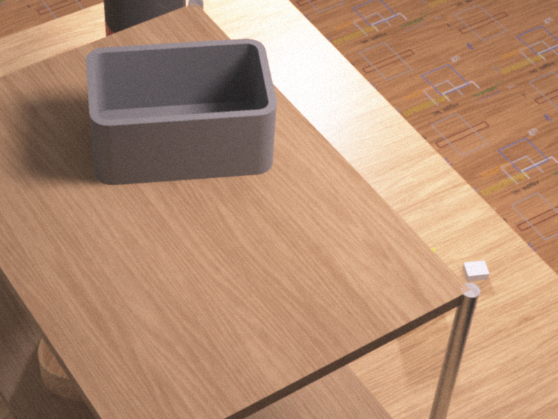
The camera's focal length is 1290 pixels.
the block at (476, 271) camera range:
136 cm.
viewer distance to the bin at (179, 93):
113 cm.
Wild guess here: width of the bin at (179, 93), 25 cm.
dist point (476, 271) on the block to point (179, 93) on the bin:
41.3 cm.
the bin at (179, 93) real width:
15 cm.
